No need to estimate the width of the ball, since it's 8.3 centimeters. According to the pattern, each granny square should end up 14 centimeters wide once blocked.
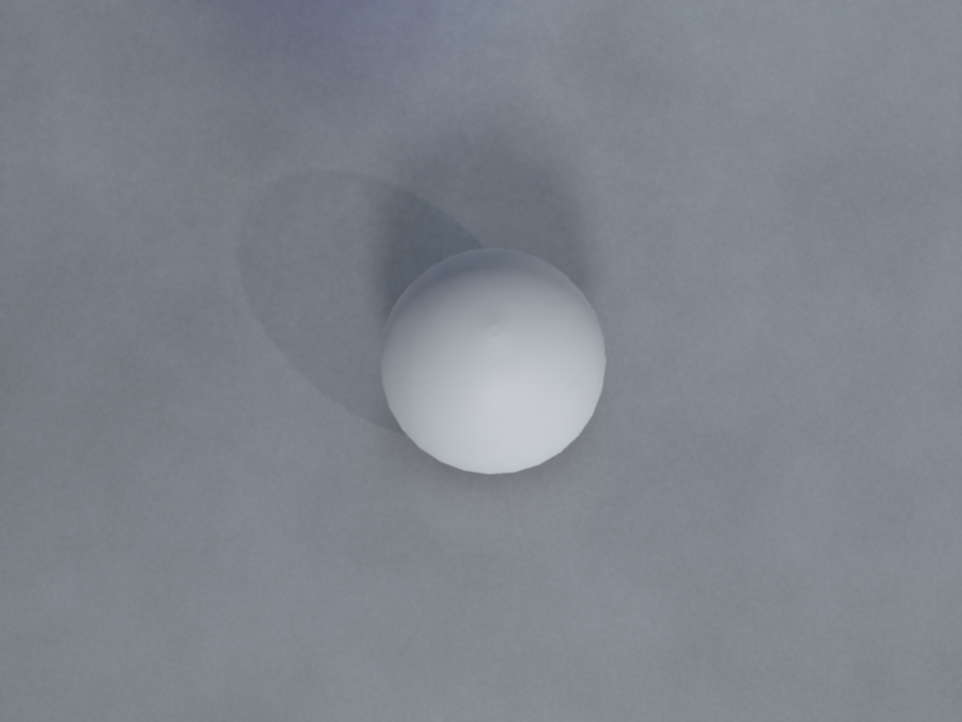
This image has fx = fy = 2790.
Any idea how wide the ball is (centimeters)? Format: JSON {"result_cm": 8.3}
